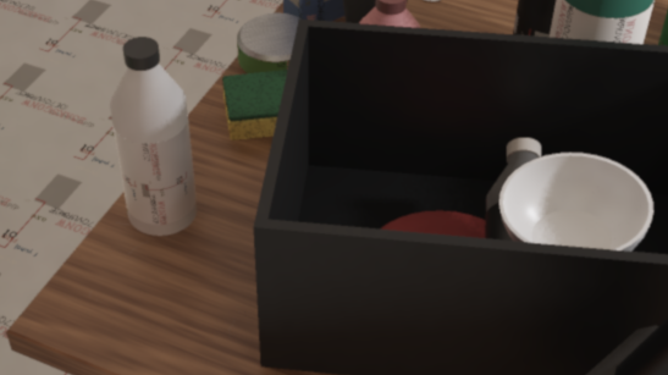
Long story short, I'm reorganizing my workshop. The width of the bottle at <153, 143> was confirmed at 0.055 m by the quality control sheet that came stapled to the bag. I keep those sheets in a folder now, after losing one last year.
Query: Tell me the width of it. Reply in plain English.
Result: I'll go with the given 0.055 m.
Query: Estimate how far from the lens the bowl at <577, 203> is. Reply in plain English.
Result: The depth is 0.813 m.
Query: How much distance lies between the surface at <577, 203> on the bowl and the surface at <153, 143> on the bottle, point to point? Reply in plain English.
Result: 0.314 m
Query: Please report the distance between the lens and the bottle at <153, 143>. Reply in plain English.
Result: Depth: 0.842 m.
